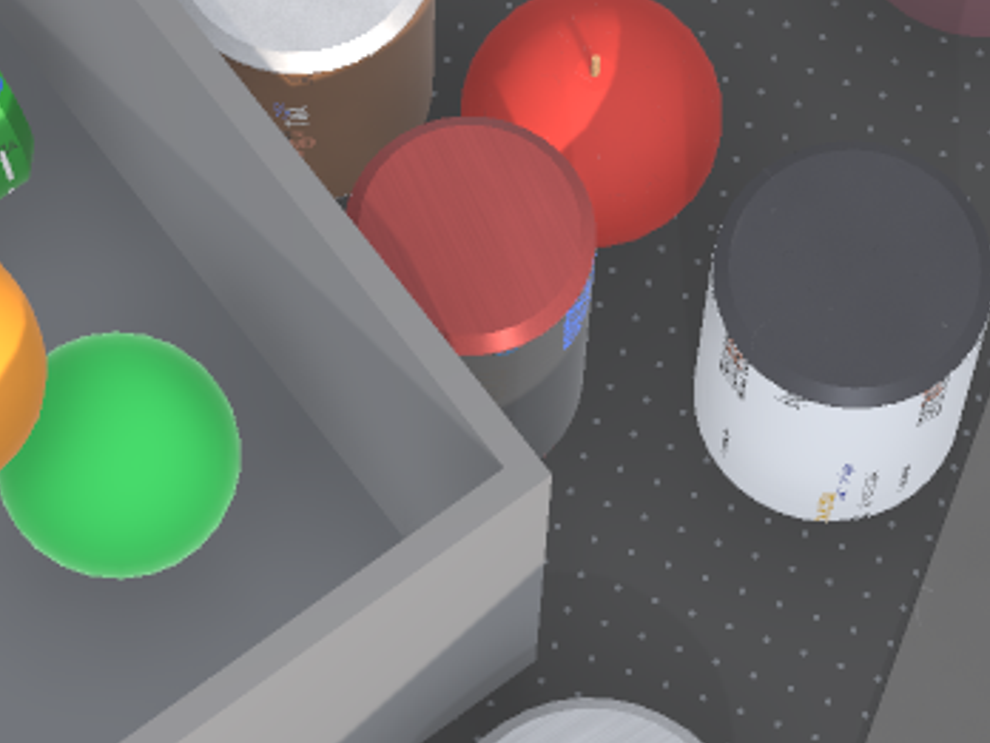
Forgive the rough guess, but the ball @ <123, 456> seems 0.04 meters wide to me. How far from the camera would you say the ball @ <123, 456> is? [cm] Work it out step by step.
True size ≈ 5.6 cm
Edge pixels: (38, 422), (230, 502)
Size in the image = sqrt((230 - 38)^2 + (502 - 422)^2) = 208 px
Focal length ≈ 6460 px
Depth = focal length * true size / size in the image = 6460 * 5.6 / 208 = 173.9 cm
